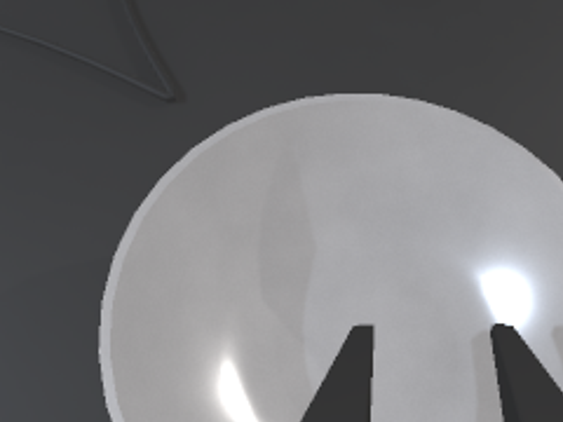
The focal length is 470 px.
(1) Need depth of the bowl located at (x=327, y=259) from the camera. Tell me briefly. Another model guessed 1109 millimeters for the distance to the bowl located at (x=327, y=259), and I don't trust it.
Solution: The depth is 167 millimeters.
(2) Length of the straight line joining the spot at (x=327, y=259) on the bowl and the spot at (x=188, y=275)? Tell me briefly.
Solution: 50 millimeters
